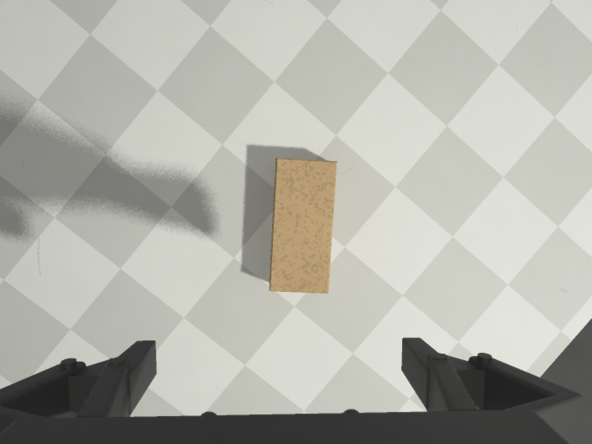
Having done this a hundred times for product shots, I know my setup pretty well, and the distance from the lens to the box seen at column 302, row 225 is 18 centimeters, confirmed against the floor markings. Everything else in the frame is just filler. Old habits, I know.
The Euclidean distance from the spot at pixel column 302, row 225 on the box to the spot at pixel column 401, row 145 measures 6 centimeters.
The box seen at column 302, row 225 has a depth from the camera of 18 centimeters.
